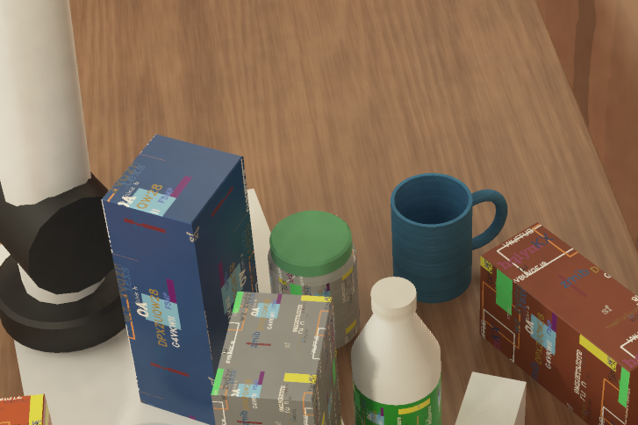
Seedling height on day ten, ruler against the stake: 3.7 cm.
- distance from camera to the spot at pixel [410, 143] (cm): 147.4
